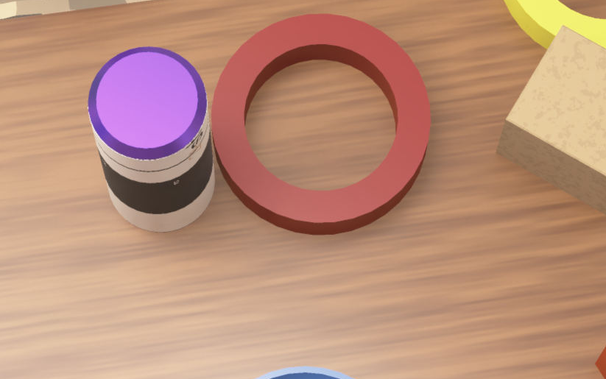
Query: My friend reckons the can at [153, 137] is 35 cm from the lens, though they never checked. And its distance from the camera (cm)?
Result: 105
